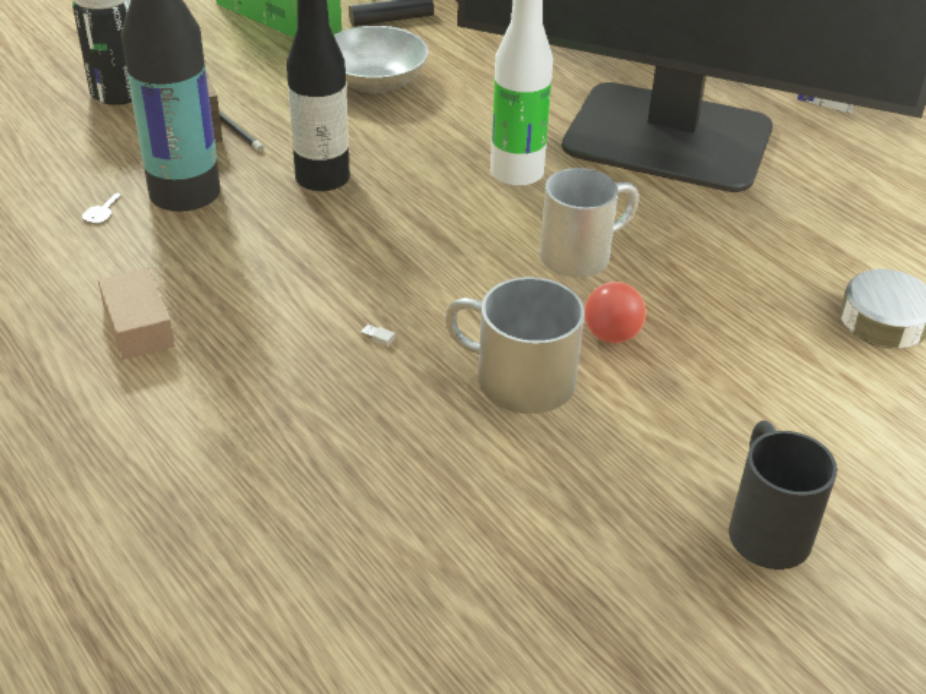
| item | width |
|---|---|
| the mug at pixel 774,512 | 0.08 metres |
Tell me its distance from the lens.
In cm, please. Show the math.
Physical size = 8.0 cm (your figure)
Edge pixels: (740, 485), (822, 513)
Size in the image = √((822 - 740)² + (513 - 485)²) = 87 px
Focal length ≈ 1220 px
Distance from the camera = focal length × physical size / size in the image = 1220 × 8.0 / 87 = 112.2 cm
